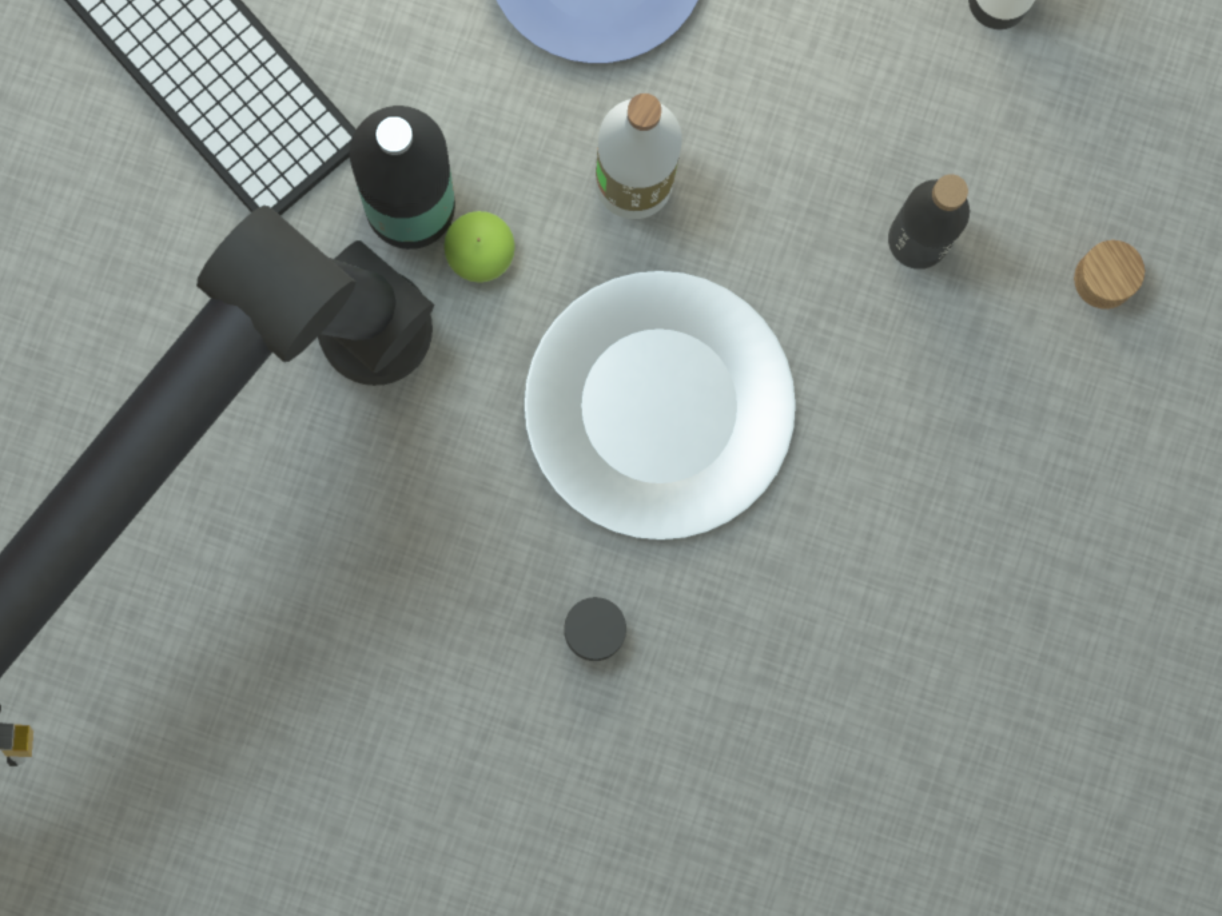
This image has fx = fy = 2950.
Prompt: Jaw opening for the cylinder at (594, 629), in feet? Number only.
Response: 0.2

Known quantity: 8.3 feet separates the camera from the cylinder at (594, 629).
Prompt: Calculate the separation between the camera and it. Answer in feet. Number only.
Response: 8.3

